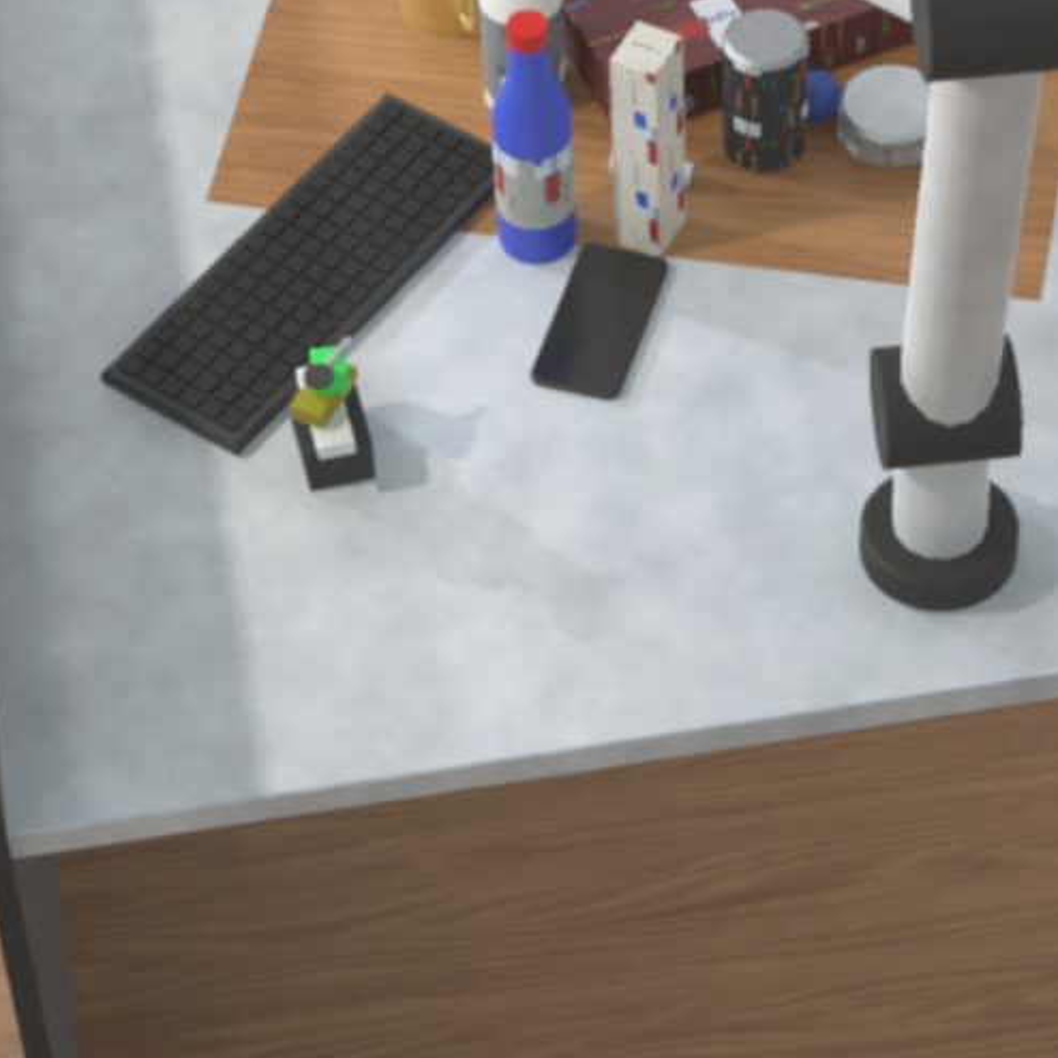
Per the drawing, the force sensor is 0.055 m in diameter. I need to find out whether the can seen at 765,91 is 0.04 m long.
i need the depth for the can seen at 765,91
3.67 m

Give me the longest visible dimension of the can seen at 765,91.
0.13 m

